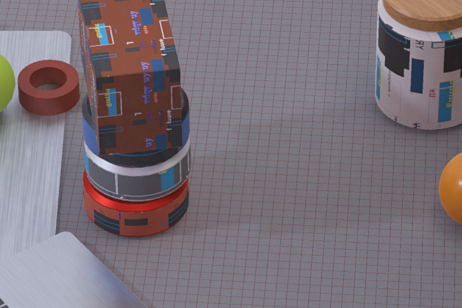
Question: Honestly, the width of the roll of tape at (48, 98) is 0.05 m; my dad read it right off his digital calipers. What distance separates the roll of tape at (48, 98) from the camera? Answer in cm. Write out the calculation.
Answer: Physical size ≈ 5.0 cm (as stated)
Opposite edges: (17, 89), (78, 85)
Size in pixels = sqrt((78 - 17)^2 + (89 - 85)^2) = 61 px
Focal length ≈ 2800 px
Depth = focal length * physical size / size in pixels = 2800 * 5.0 / 61 = 229.5 cm
